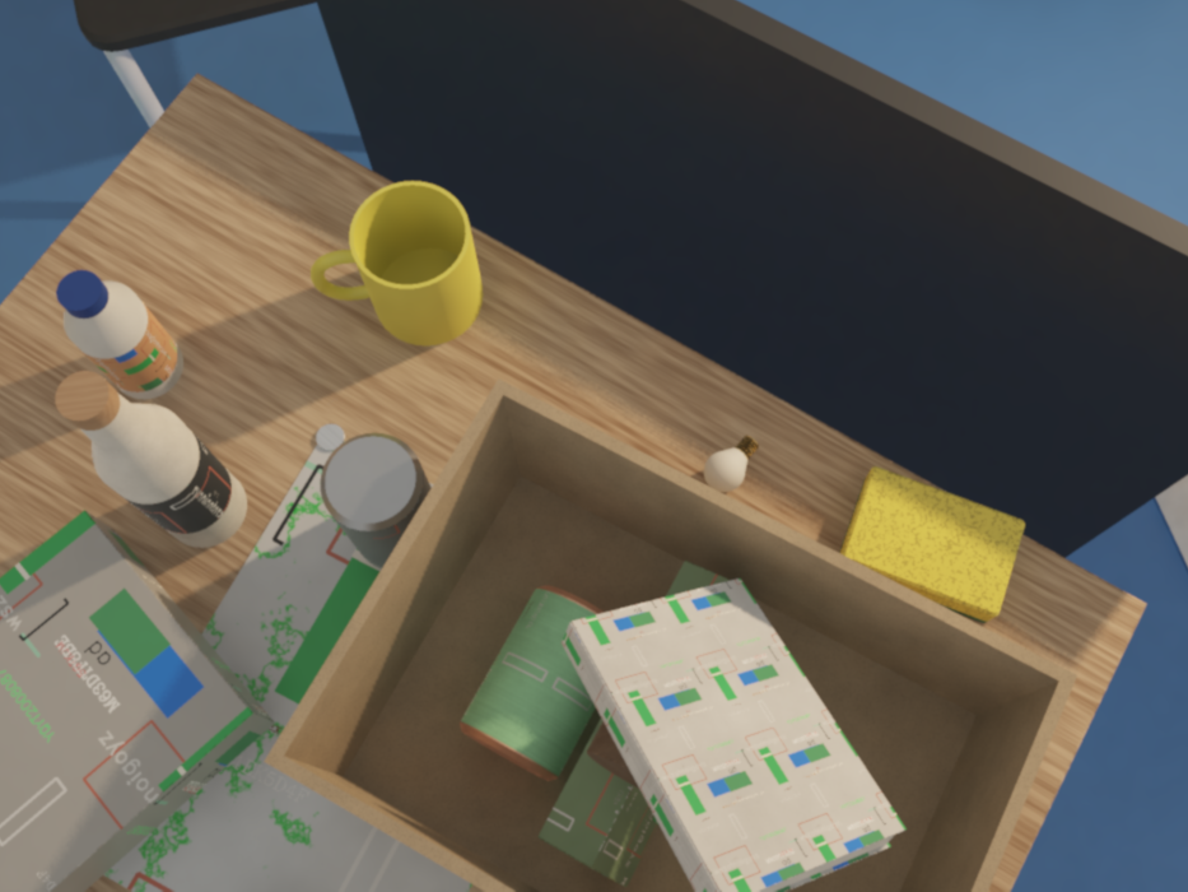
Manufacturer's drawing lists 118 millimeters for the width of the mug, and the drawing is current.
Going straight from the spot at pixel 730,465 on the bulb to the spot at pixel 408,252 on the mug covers 327 millimeters.
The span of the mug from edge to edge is 118 millimeters.
